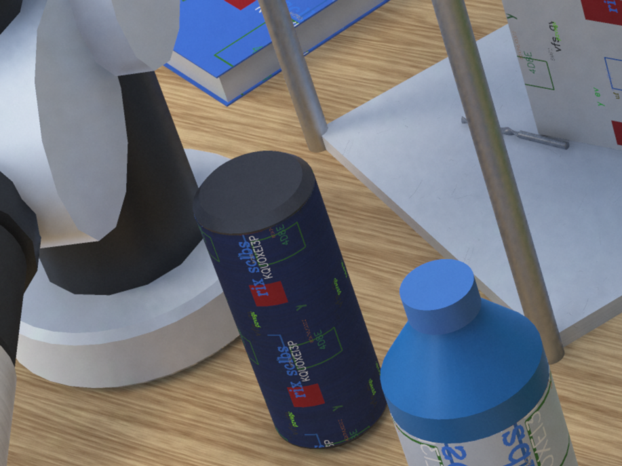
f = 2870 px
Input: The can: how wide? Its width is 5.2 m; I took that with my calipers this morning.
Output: It looks closer to 5.2 centimetres, so I'd double-check that 5.2 m.
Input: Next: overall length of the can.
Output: It measures roughly 13.9 centimetres.
